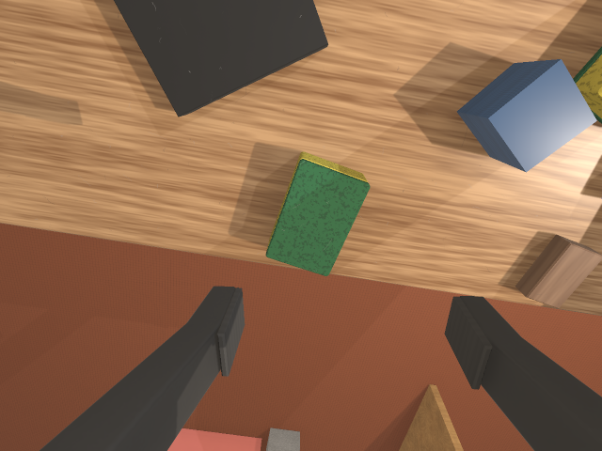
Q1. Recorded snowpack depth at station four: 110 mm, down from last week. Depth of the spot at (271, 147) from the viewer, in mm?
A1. approximately 268 mm

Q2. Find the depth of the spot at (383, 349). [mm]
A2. approximately 1528 mm

